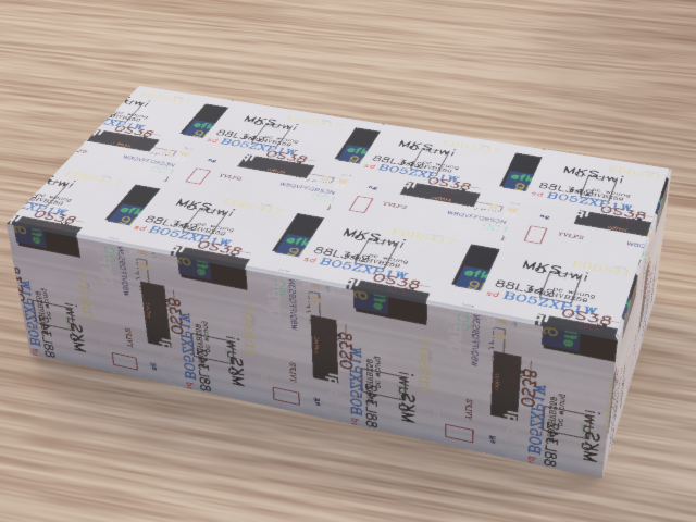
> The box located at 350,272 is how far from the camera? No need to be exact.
0.39 m
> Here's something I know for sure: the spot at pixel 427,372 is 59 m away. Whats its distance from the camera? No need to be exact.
I think there's been a mix-up: it looks like 0.4 m, not 59 m.
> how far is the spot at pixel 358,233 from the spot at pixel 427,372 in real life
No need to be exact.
0.04 m
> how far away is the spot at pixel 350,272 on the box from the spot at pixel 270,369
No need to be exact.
0.04 m
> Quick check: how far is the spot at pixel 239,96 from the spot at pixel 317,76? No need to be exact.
0.03 m
